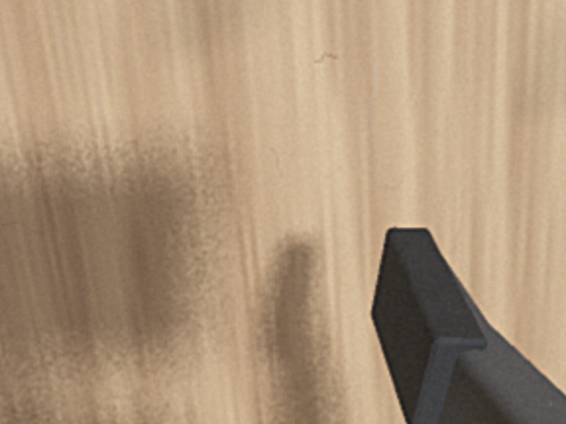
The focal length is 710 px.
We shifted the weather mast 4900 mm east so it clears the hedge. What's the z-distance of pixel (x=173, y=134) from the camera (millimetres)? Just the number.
151
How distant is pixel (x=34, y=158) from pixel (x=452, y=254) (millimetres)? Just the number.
95
